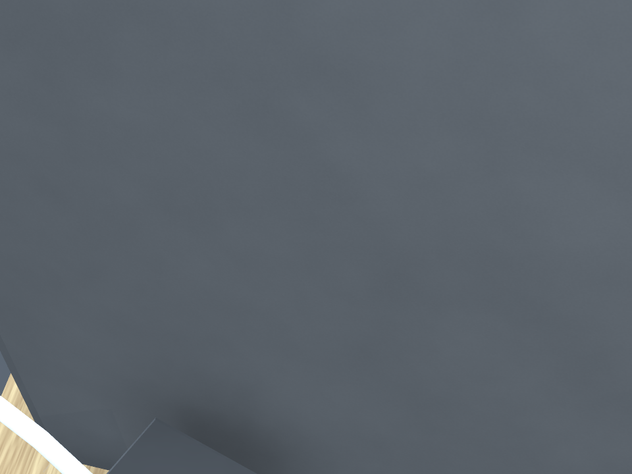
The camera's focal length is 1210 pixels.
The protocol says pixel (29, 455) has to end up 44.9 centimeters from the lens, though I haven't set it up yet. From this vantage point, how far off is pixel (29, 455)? approximately 62.3 centimeters
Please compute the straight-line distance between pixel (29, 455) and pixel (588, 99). approximately 39.1 centimeters
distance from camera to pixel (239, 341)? approximately 48.8 centimeters
